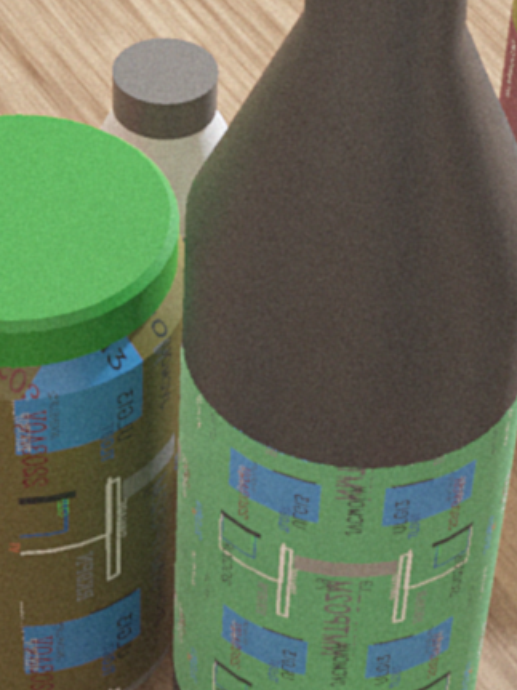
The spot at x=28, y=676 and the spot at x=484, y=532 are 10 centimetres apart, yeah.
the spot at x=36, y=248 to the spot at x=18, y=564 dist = 5.9 centimetres.
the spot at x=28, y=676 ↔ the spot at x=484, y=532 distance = 10 centimetres.
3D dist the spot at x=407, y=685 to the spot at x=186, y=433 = 5.9 centimetres.
